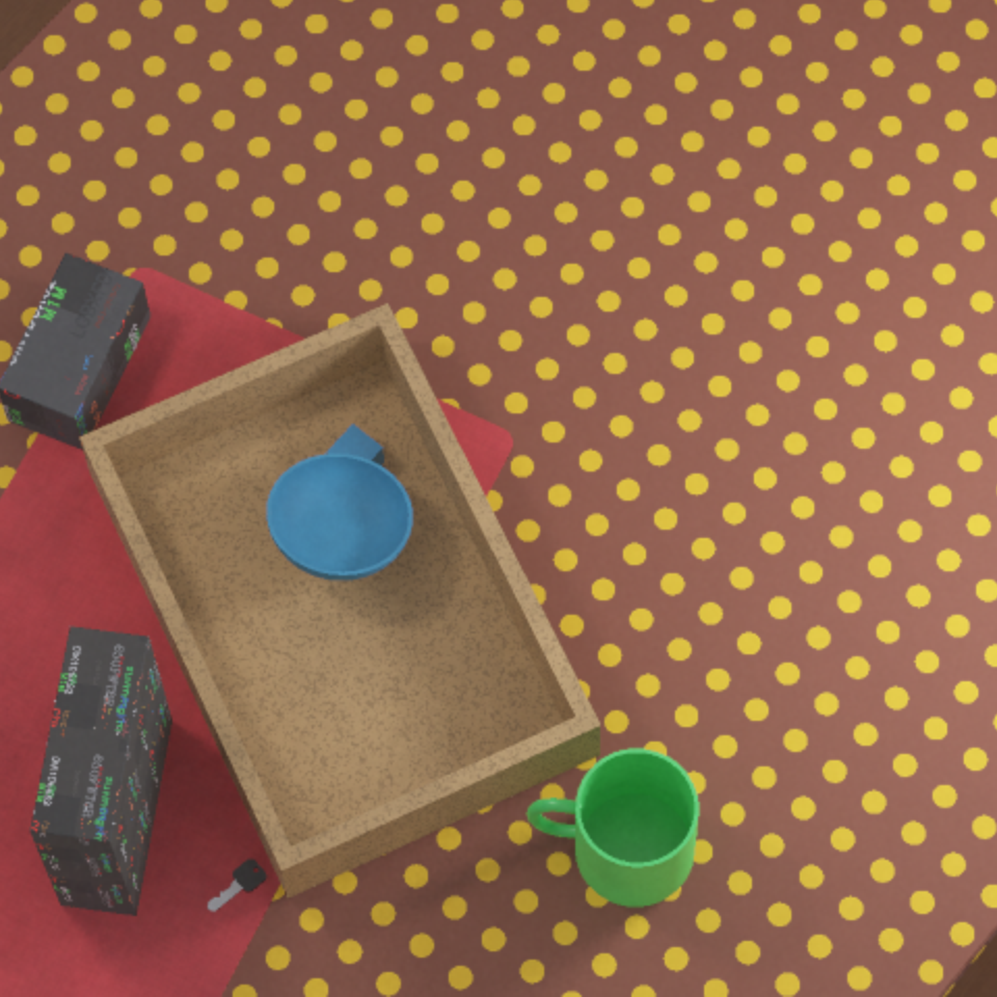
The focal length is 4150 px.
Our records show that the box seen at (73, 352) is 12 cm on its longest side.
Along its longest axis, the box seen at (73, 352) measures 12 cm.
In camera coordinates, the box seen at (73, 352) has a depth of 280 cm.
